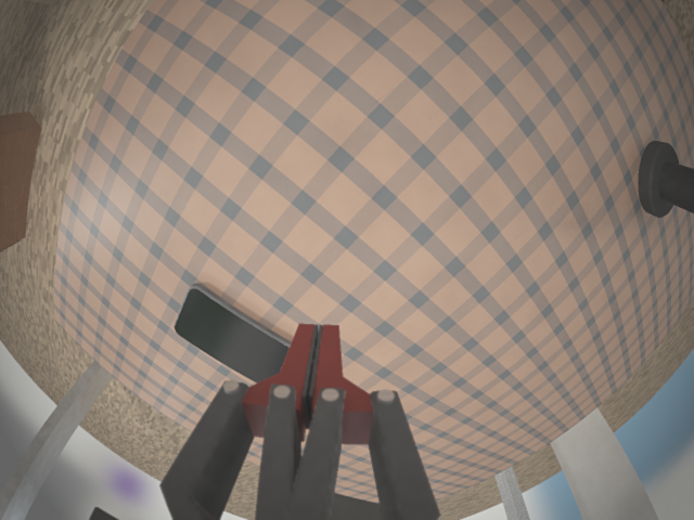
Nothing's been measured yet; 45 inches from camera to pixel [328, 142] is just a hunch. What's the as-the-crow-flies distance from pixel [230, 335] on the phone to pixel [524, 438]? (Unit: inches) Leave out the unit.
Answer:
20.1
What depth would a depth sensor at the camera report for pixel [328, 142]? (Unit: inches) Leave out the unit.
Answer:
7.4
